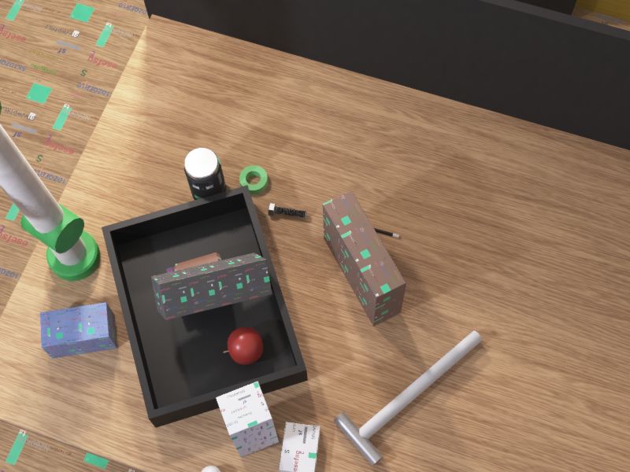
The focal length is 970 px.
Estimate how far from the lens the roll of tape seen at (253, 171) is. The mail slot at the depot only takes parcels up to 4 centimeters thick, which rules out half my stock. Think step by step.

Physical span ≈ 5.7 cm
Edges: (239, 179), (267, 179)
Span in the image = 267 - 239 = 28 px
Distance from the camera = focal length × physical span / span in the image = 970 × 5.7 / 28 = 197.5 cm
